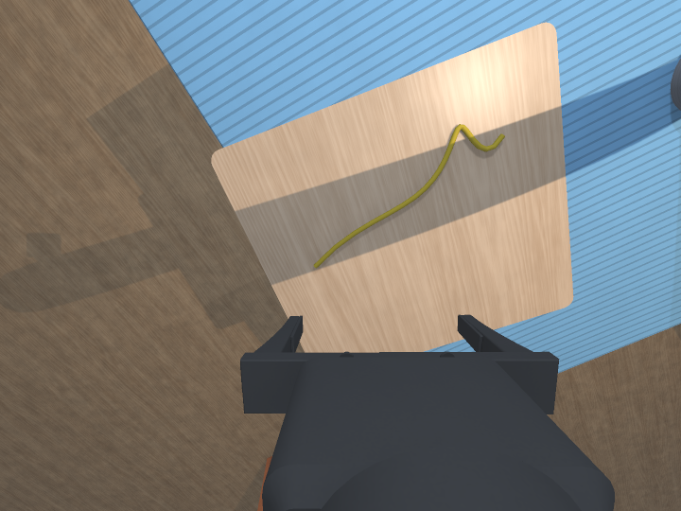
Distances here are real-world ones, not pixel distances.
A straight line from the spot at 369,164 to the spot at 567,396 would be 206.9cm long.
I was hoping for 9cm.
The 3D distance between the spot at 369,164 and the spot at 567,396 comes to 206.9cm.
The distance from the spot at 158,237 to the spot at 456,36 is 130.7cm.
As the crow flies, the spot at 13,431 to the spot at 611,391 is 335.6cm.
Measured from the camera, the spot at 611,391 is 171cm away.
